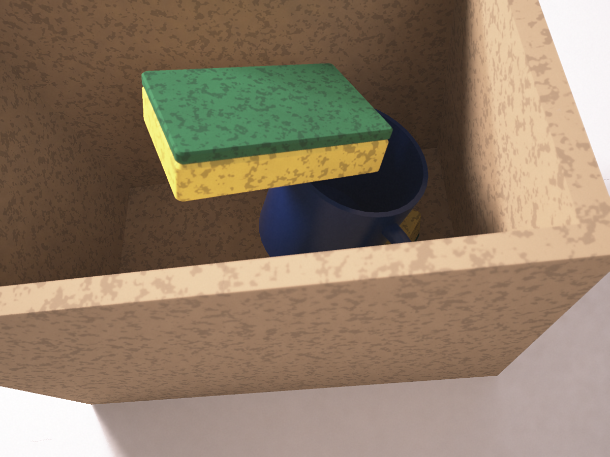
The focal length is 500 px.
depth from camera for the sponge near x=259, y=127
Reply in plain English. Somewhere near 21.5 centimeters.
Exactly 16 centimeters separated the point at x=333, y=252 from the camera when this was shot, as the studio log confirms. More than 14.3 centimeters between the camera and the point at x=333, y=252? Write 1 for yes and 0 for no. 1
